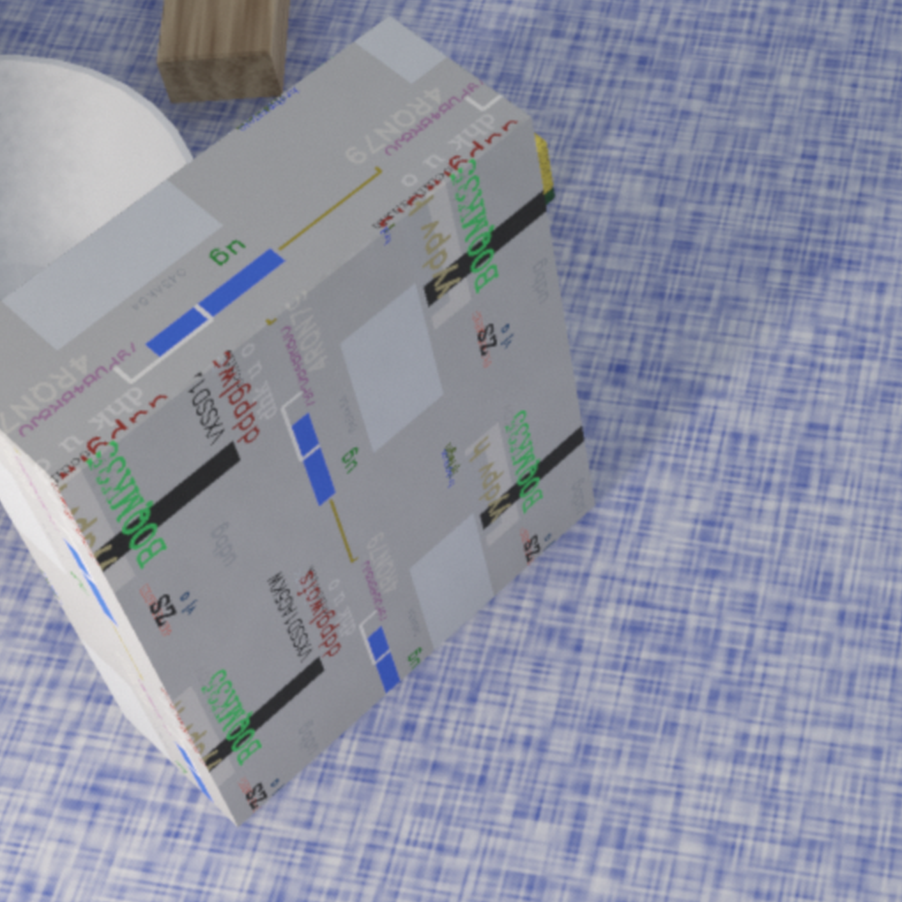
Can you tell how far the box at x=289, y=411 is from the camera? 0.618 m.
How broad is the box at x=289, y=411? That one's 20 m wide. That 20 m doesn't fit this picture. I'd estimate 0.181 m.
